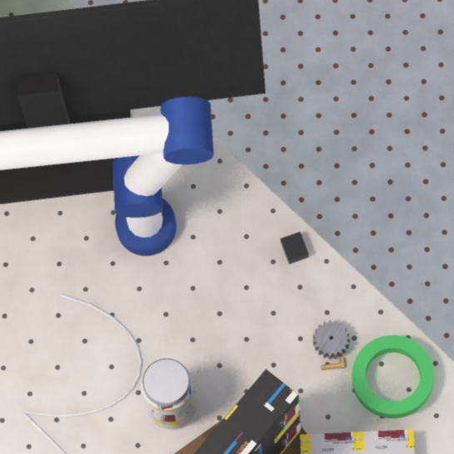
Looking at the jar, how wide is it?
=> 0.2 feet
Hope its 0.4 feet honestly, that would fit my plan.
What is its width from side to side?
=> 0.2 feet
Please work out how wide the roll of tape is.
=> 0.4 feet
